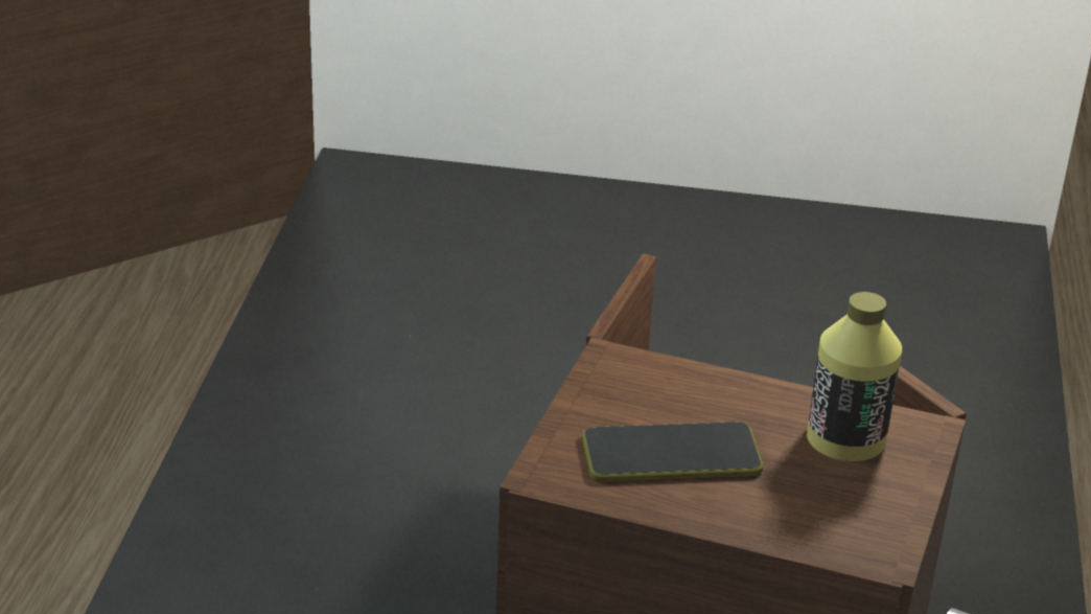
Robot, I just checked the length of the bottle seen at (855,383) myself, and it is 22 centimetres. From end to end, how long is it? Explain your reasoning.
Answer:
True span = 22.0 cm (as stated)
So the length is 22.0 cm.
